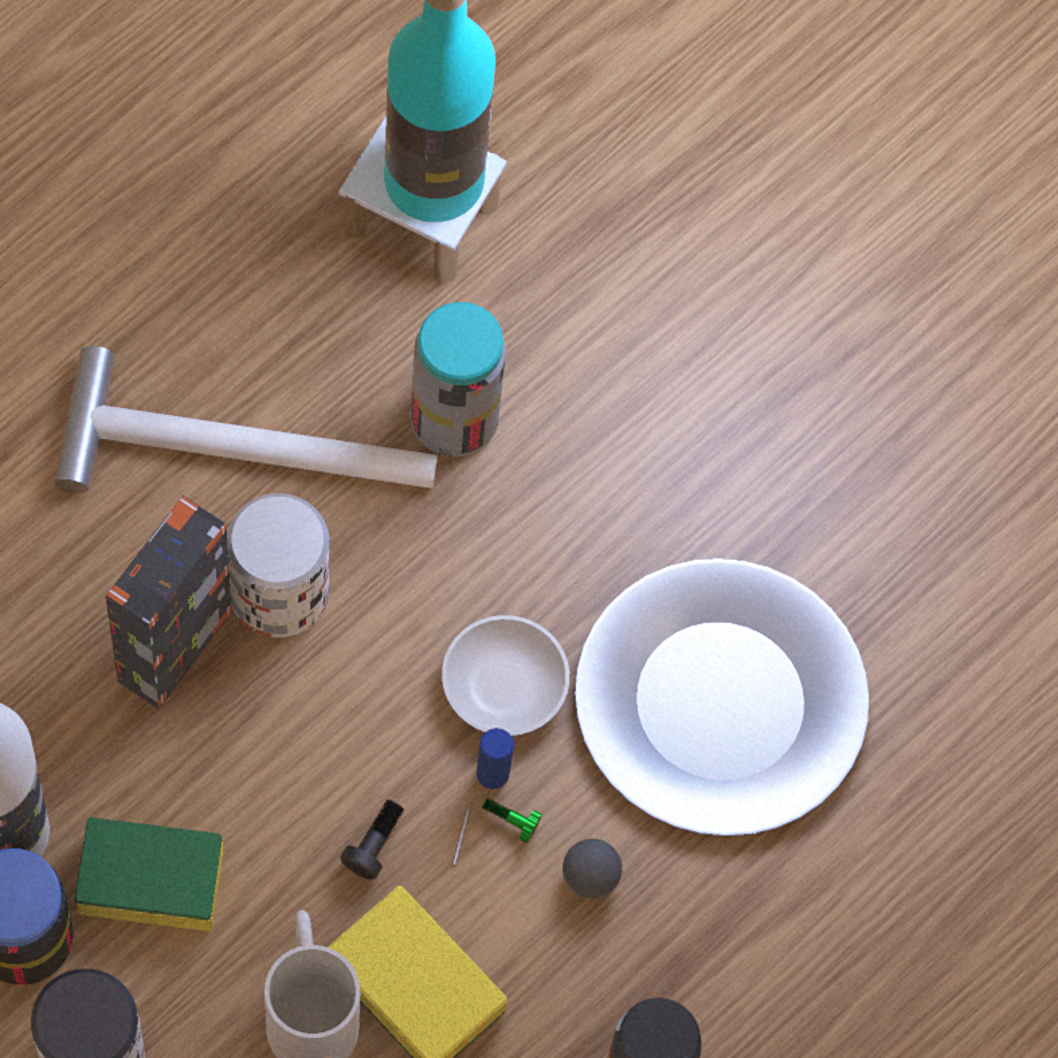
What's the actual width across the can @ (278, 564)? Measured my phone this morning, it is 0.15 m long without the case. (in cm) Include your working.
Depth ≈ 280.7 cm
Edges: (228, 565), (328, 565)
Apparent size = 328 − 228 = 100 px
Focal length ≈ 3920 px
Physical size = depth × apparent size ÷ focal length = 280.7 × 100 ÷ 3920 = 7.2 cm
